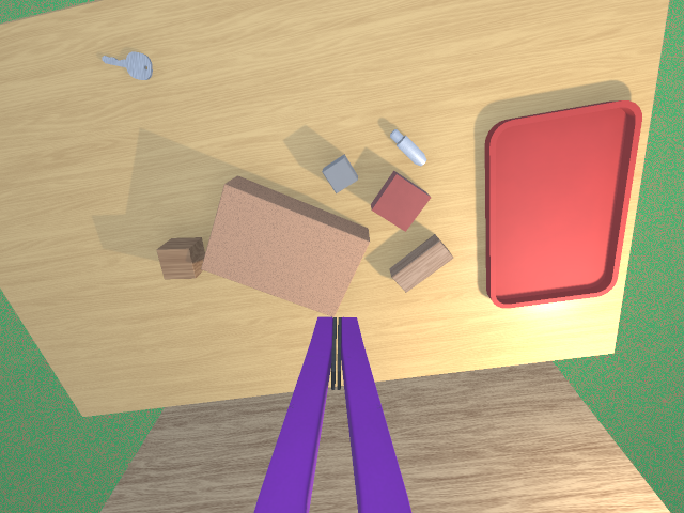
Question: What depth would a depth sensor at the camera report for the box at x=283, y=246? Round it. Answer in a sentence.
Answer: The camera is separated from the box at x=283, y=246 by 0.42 meters.

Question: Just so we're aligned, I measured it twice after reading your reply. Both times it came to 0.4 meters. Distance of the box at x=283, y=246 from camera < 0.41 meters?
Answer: yes

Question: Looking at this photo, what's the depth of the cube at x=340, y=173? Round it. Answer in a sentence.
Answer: The range from the camera to the cube at x=340, y=173 is 0.39 meters.

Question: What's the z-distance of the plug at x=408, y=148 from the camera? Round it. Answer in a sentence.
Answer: The z-distance from the camera to the plug at x=408, y=148 is 0.39 meters.

